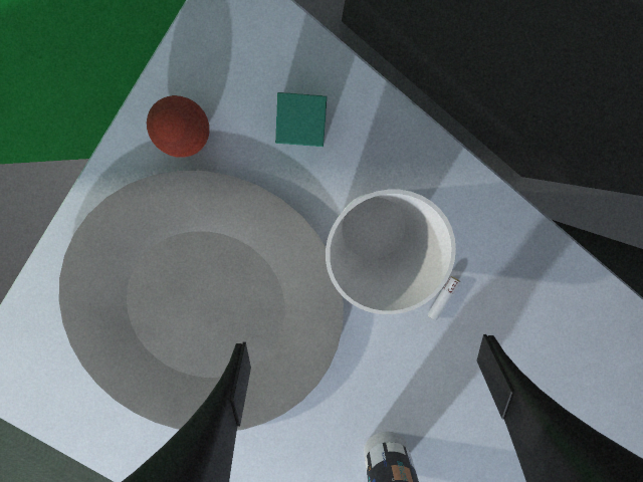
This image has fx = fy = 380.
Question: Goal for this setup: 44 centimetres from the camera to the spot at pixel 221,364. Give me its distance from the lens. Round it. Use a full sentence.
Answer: The distance from the camera to the spot at pixel 221,364 is 38 centimetres.

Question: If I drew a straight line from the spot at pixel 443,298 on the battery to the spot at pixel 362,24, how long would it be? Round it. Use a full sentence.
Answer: The 3D distance between the spot at pixel 443,298 on the battery and the spot at pixel 362,24 comes to 94 centimetres.

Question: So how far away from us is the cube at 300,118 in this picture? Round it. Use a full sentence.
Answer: In camera coordinates, the cube at 300,118 has a depth of 29 centimetres.

